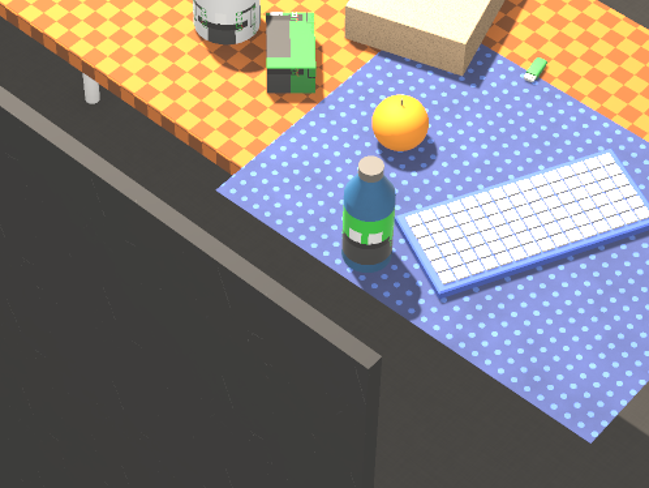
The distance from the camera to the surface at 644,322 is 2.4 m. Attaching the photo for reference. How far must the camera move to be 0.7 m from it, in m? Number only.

1.7

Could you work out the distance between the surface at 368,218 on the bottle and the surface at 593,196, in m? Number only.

0.32

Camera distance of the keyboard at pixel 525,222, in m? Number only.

2.47

